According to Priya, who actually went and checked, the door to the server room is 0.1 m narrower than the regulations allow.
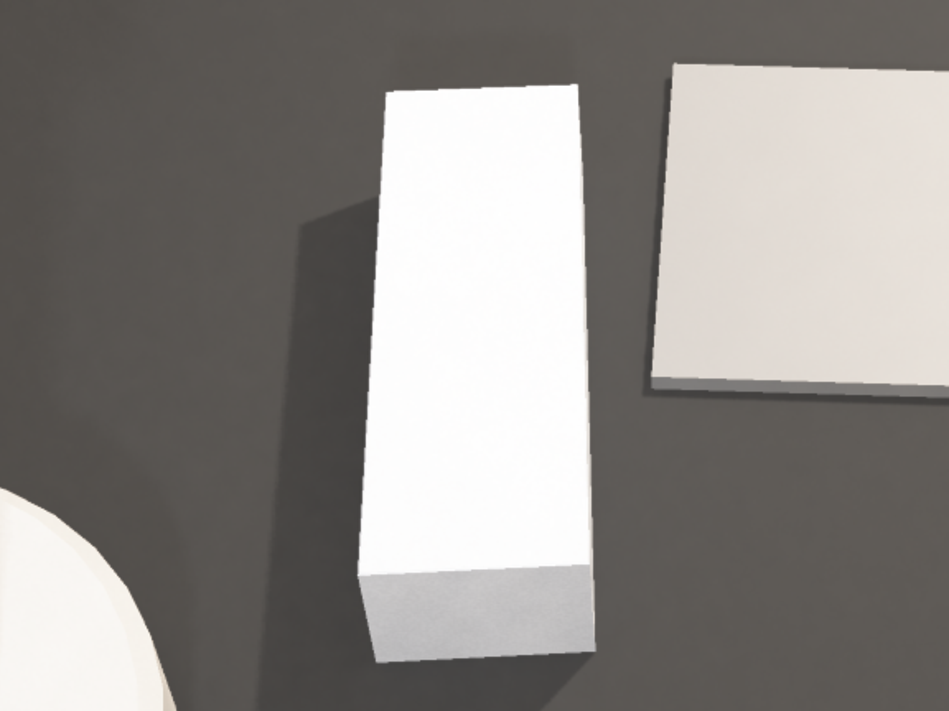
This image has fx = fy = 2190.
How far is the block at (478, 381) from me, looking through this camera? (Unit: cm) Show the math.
Actual size ~ 4.6 cm
Edge pixels: (369, 376), (586, 371)
Apparent size = sqrt((586 - 369)**2 + (376 - 371)**2) = 217 px
Depth = focal length * actual size / apparent size = 2190 * 4.6 / 217 = 46.4 cm
